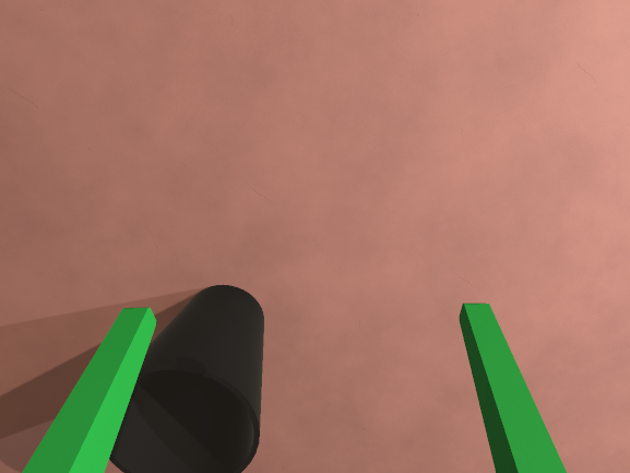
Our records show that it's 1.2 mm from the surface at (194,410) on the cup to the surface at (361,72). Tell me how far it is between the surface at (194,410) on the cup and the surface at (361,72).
Roughly 238 mm. The 1.2 mm figure must have the wrong number or unit.
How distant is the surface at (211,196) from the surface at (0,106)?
approx 136 mm
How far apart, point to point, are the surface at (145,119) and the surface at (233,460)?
209 mm
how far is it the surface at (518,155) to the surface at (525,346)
Somewhere around 153 mm.
